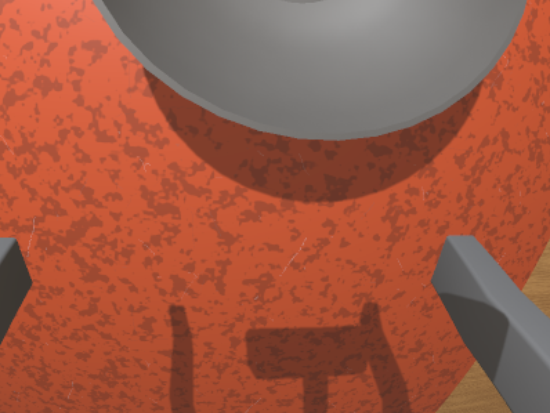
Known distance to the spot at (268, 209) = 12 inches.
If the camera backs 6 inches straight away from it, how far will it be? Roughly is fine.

18 inches

